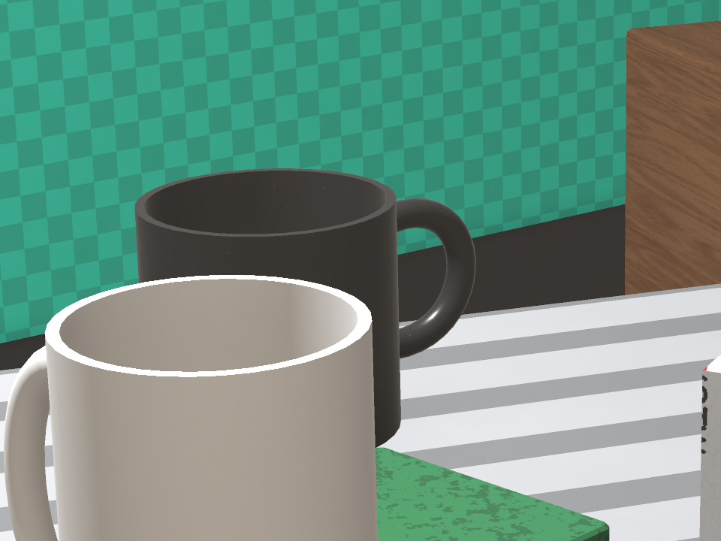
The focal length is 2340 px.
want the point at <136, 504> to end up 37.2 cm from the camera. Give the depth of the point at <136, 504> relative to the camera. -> About 48.4 cm
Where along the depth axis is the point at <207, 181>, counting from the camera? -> About 77.7 cm
